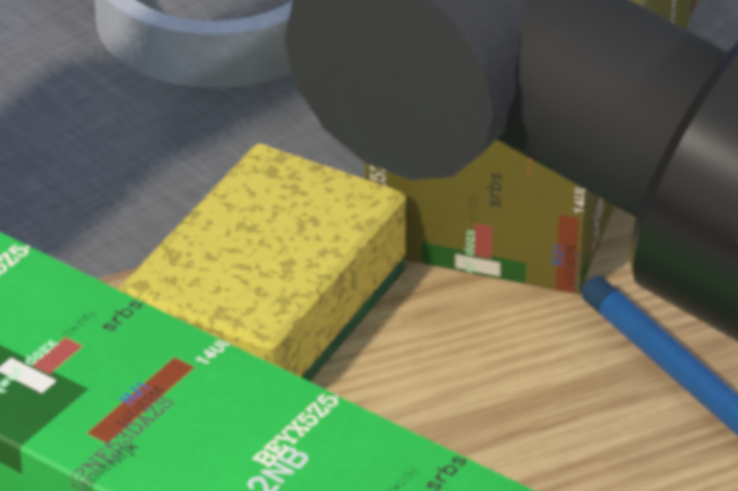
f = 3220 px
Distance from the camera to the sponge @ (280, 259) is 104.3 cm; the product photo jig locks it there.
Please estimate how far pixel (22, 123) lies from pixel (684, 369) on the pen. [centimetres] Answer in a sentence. It comes to 26.8 cm.
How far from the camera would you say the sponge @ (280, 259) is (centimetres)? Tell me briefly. Using the given value, 104.3 cm.
